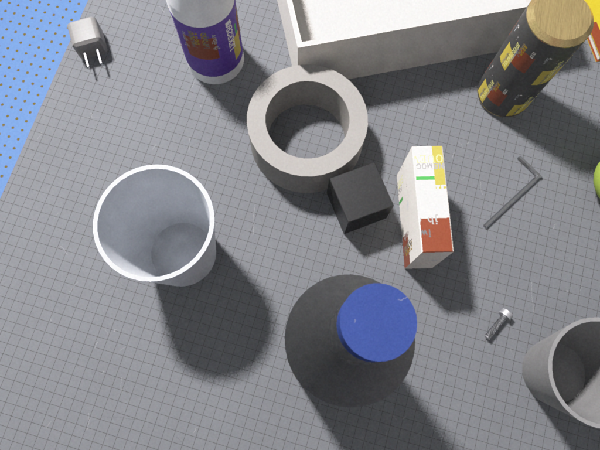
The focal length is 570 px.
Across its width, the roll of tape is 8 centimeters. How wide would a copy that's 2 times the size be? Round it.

16 centimeters

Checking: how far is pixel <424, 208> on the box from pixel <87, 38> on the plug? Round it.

Approx. 27 centimeters

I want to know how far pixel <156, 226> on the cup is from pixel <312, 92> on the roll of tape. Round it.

Approx. 14 centimeters

